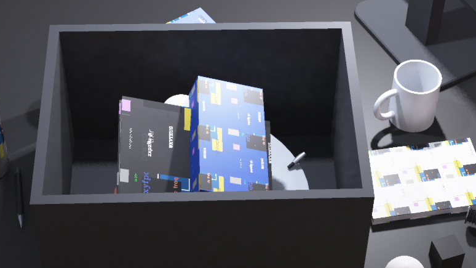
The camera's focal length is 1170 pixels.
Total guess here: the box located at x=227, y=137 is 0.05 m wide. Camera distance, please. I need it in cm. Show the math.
Real span: about 9.6 cm
Edge pixels: (189, 134), (265, 132)
Span in pixels = sqrt((265 - 189)^2 + (134 - 132)^2) = 76 px
Depth = focal length * real span / span in pixels = 1170 * 9.6 / 76 = 147.8 cm
